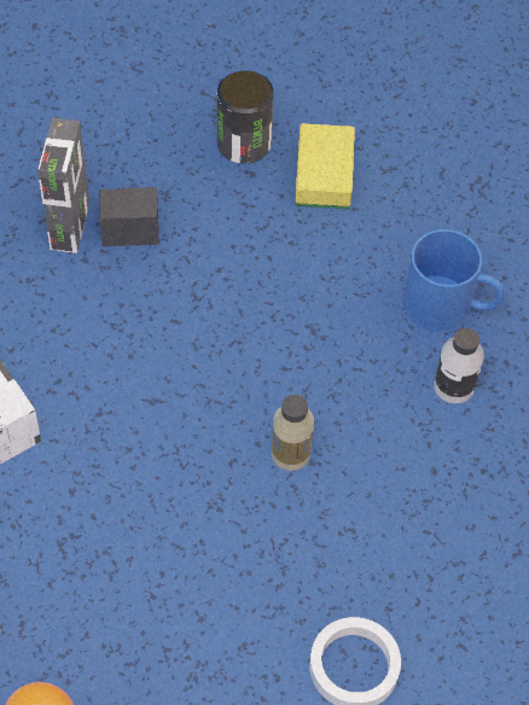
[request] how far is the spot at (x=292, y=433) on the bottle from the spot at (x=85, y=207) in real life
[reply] 0.46 m
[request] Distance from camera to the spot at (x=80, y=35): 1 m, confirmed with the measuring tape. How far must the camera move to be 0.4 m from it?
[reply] 0.6 m
